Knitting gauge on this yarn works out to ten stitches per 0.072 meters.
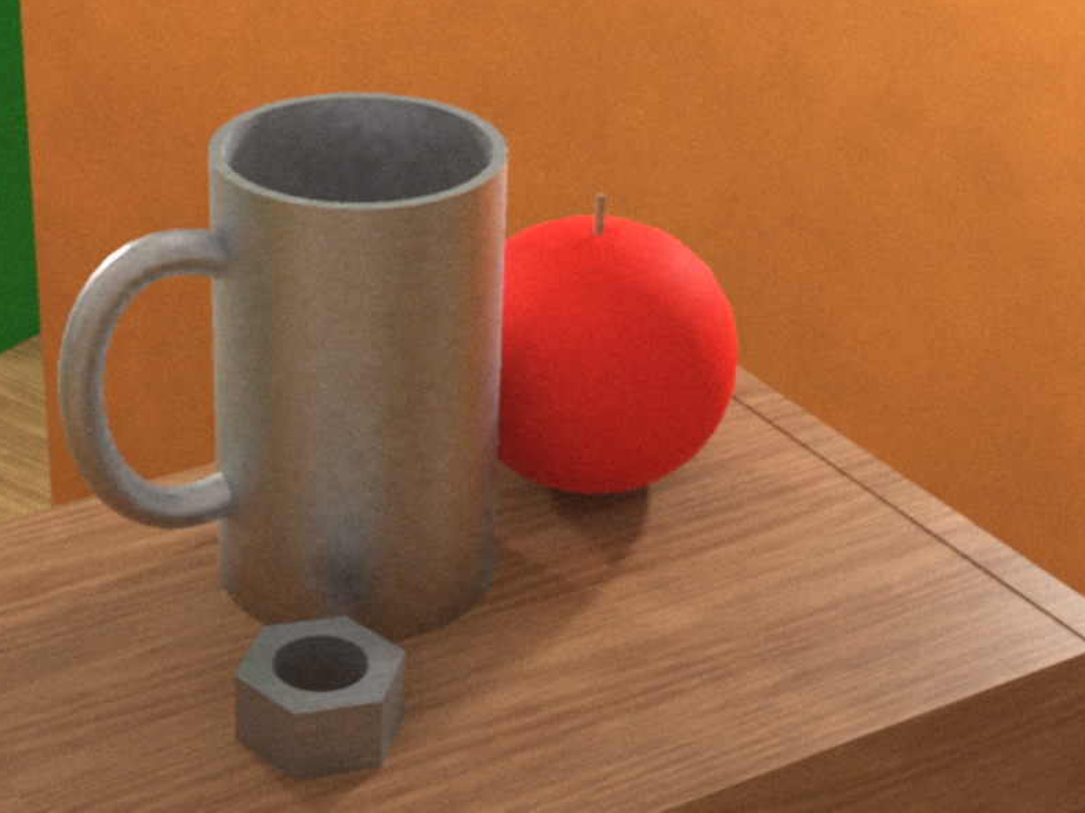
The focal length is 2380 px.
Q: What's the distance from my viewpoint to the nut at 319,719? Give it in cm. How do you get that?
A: Physical size ~ 3.5 cm
Endpoints: (235, 697), (403, 697)
Size in the image = 403 - 235 = 168 px
Distance = focal length * physical size / size in the image = 2380 * 3.5 / 168 = 49.6 cm
